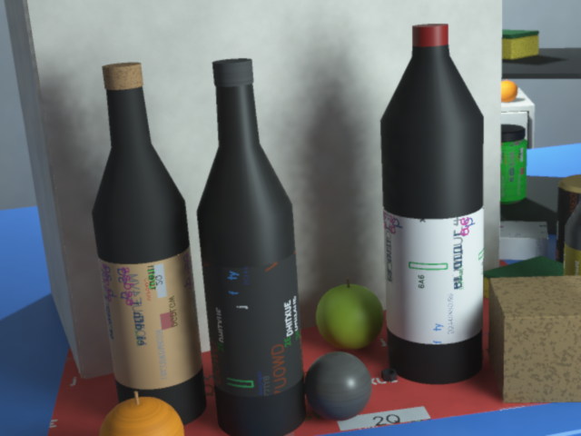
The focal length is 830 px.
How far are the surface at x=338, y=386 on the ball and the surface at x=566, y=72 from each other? About 0.585 meters apart.
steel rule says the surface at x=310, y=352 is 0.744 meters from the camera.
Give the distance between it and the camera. From what you told me, 0.744 meters.
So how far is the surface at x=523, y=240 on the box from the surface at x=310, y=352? 0.314 meters
